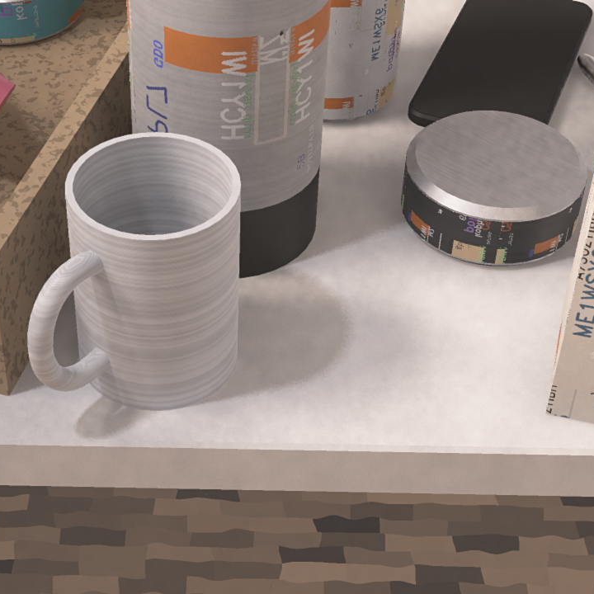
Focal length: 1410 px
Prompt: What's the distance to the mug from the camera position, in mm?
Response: 549

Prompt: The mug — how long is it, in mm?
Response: 115

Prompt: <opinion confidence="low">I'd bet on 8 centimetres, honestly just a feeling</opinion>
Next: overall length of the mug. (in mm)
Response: 115

